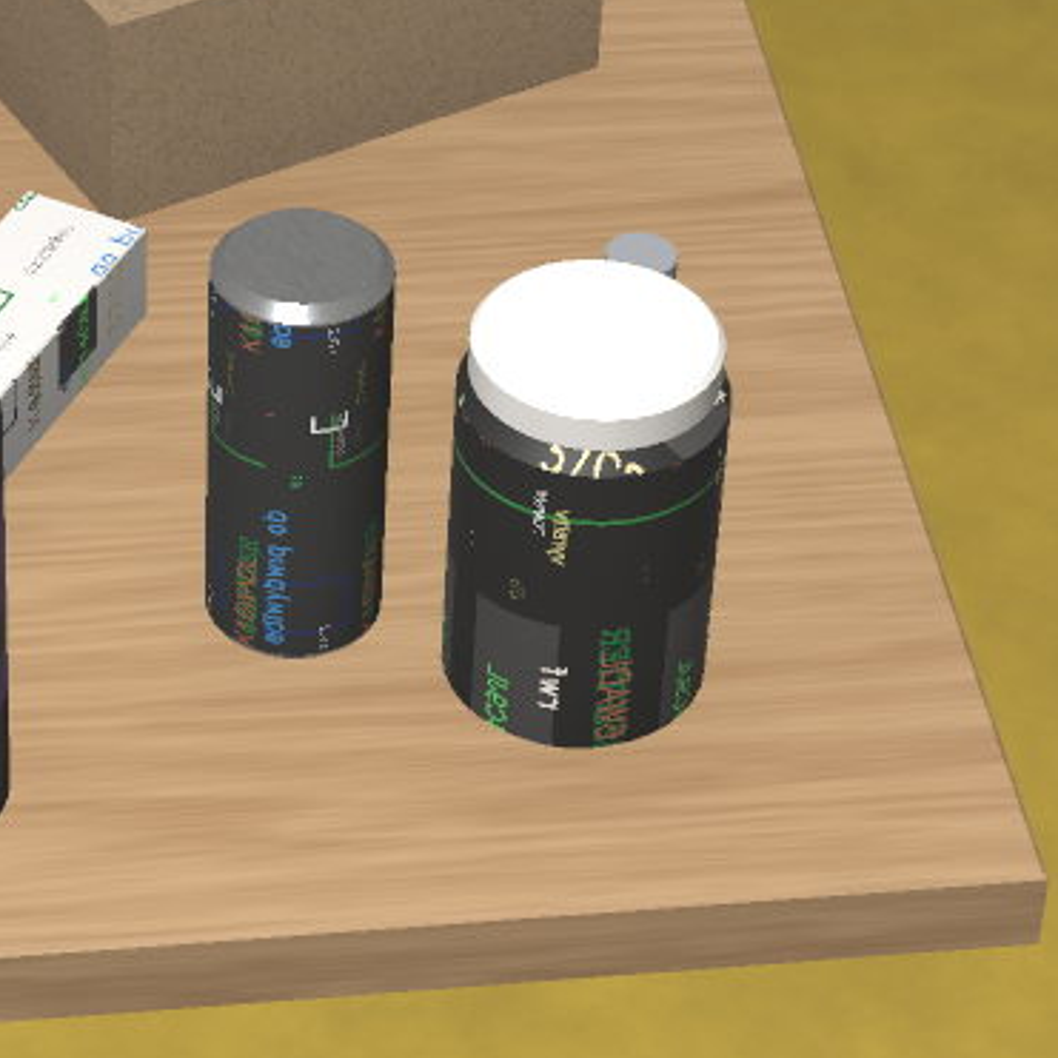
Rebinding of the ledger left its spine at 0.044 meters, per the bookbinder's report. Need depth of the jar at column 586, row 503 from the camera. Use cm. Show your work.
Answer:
Actual size ≈ 14.2 cm
Edge pixels: (558, 746), (607, 261)
Apparent size = √((607 − 558)² + (746 − 261)²) = 487 px
Focal length ≈ 4940 px
Depth = focal length × actual size ÷ apparent size = 4940 × 14.2 ÷ 487 = 144.0 cm
